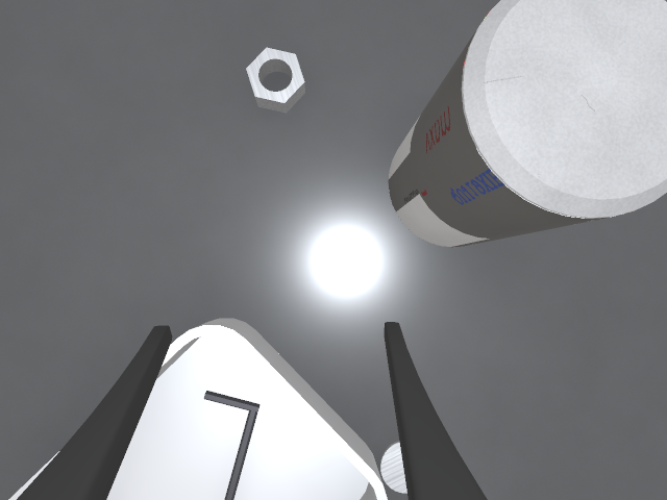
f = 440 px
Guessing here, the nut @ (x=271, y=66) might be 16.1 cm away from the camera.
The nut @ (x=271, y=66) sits 22.4 cm from the camera.
